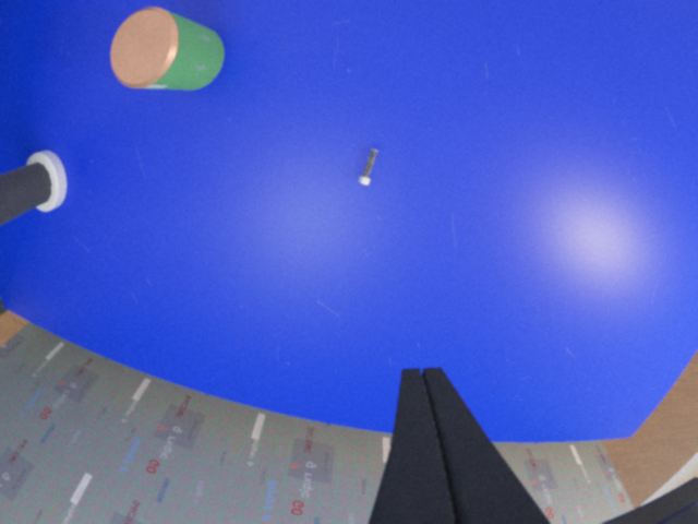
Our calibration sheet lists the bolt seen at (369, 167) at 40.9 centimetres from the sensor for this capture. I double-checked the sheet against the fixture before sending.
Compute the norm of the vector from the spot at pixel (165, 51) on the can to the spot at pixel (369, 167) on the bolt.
I get 26.7 centimetres.
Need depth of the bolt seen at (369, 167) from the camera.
That's 40.9 centimetres.
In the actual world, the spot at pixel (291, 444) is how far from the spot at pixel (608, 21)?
I get 95.9 centimetres.
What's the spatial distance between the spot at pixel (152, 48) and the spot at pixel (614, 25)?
It comes to 58.3 centimetres.
